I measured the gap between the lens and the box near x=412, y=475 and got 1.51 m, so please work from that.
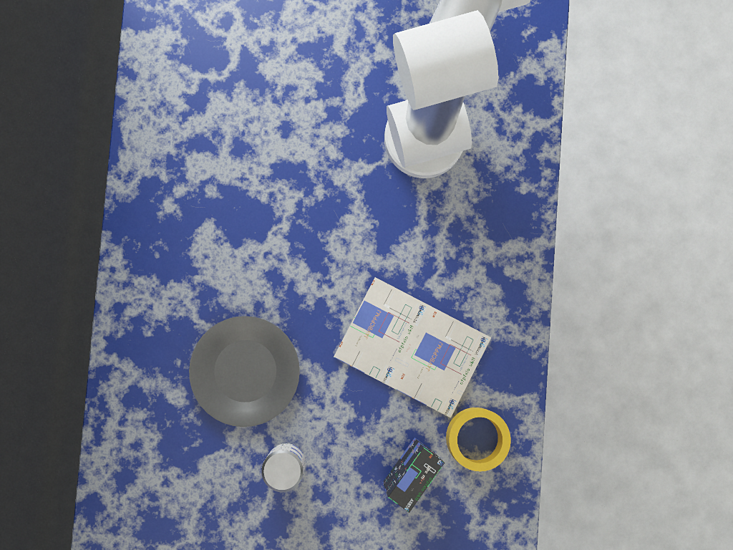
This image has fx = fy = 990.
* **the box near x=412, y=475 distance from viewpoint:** 1.51 m
